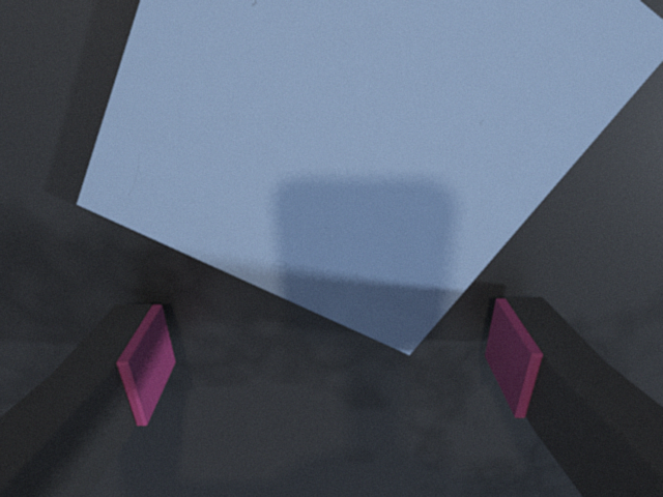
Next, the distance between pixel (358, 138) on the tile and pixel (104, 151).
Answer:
About 47 mm
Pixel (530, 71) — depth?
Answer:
About 71 mm
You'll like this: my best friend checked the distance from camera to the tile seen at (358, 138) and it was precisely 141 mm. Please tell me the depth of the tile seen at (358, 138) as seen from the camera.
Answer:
141 mm
